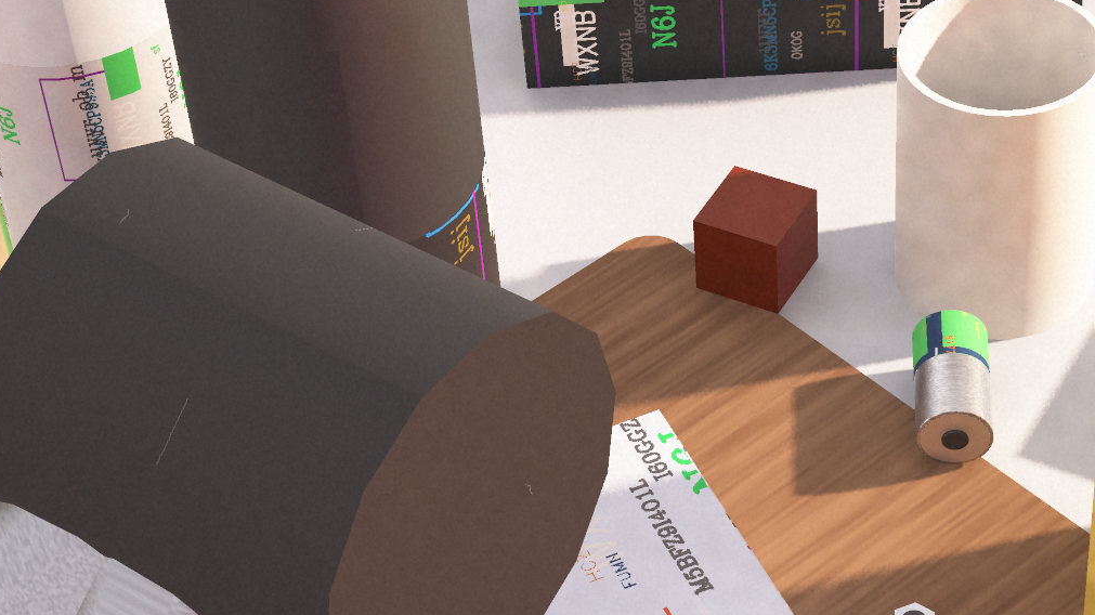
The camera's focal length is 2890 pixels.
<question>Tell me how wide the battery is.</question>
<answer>0.026 meters</answer>
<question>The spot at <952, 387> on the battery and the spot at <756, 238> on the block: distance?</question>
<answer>0.096 meters</answer>
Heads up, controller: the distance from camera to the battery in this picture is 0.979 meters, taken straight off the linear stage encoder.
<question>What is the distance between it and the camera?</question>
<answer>0.979 meters</answer>
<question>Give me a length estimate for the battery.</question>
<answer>0.055 meters</answer>
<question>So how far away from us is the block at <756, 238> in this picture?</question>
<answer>1.032 meters</answer>
